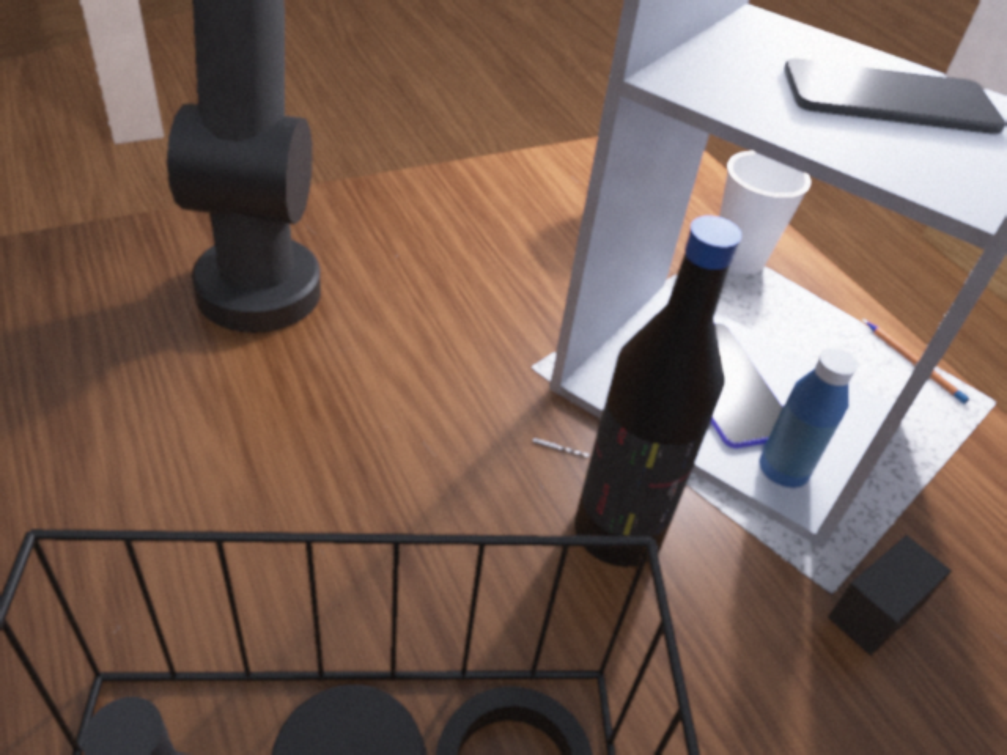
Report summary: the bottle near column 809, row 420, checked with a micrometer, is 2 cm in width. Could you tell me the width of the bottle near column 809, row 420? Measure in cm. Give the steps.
Physical span ≈ 2.0 cm (your figure)
There's nothing to calculate: the width is 2.0 cm.
